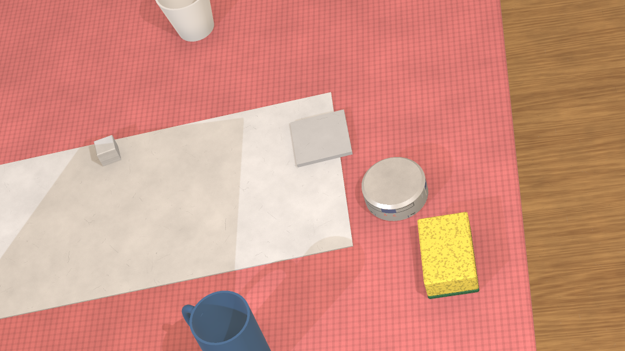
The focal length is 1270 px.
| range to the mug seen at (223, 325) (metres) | 1.57 |
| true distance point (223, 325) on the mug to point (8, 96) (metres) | 0.62 |
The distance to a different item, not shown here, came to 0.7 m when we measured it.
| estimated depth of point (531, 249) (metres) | 2.3 |
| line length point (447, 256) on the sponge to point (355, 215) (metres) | 0.17 |
